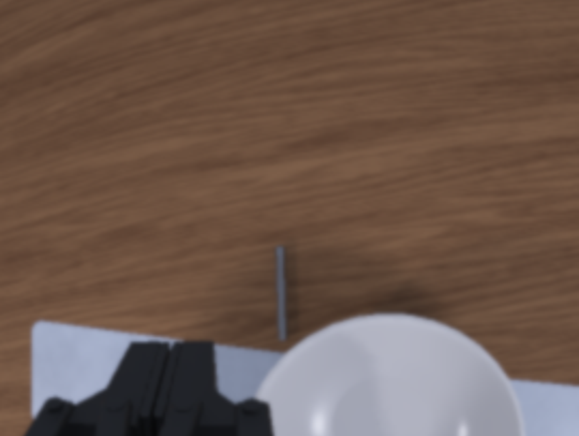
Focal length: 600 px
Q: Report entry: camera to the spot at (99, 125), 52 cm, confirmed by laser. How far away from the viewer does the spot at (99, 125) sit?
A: 52 cm.
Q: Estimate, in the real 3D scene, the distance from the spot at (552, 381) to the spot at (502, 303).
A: It comes to 8.4 cm.
